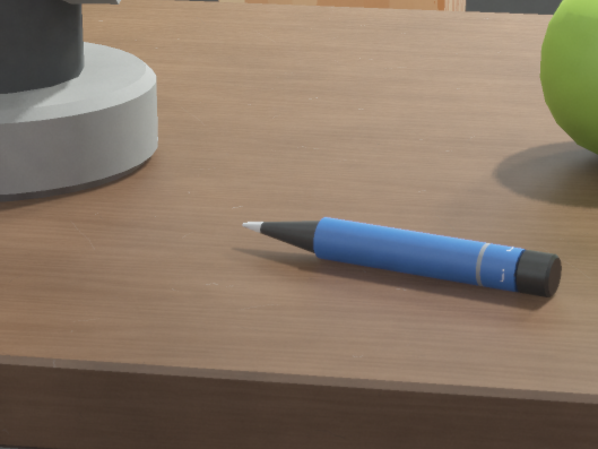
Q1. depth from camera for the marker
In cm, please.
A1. Roughly 57.6 cm

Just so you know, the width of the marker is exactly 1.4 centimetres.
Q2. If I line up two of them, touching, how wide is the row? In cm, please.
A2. 2.8 cm

